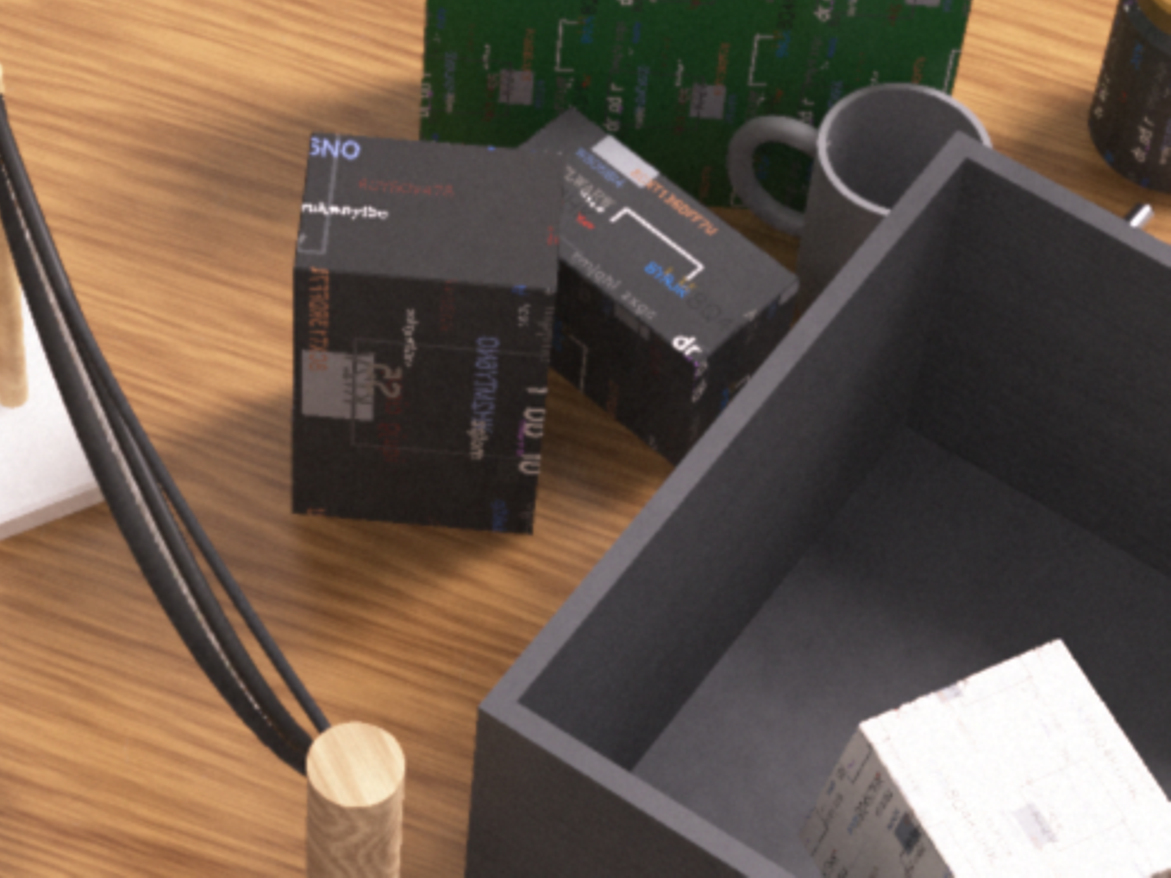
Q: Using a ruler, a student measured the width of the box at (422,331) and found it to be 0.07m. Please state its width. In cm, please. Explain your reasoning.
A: True size ≈ 7.0 cm (from the question)
There's nothing to calculate: the width is 7.0 cm.
